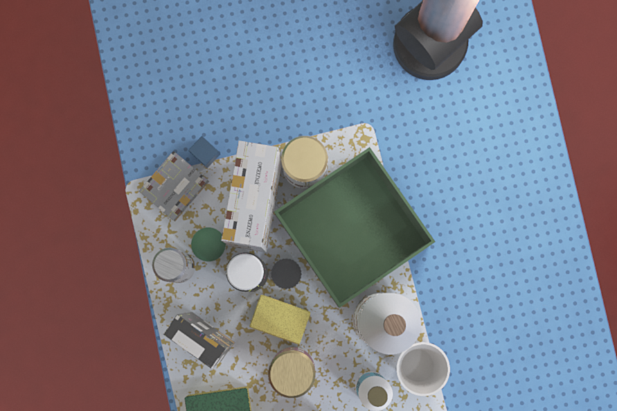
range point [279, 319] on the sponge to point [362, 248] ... 0.18m
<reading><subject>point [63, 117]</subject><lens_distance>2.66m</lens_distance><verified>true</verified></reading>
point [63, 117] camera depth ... 2.66m
